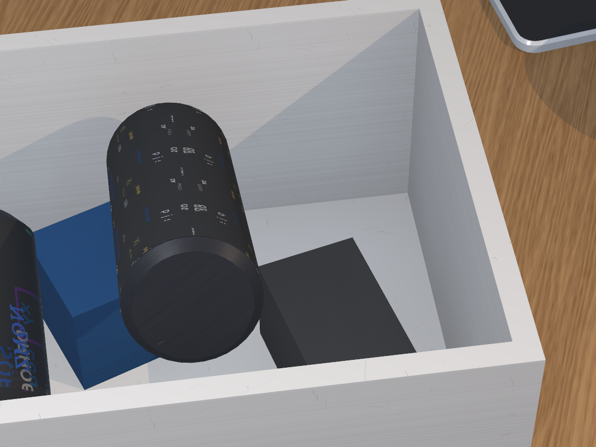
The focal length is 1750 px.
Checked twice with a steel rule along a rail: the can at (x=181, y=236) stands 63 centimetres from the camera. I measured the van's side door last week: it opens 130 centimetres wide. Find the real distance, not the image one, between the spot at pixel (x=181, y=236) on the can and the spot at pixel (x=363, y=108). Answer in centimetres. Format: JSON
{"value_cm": 18.2}

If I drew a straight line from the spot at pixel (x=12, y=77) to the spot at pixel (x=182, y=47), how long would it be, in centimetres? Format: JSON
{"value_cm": 7.4}

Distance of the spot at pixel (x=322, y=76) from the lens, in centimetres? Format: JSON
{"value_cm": 76.9}

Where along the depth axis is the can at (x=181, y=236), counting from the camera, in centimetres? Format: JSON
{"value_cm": 63}

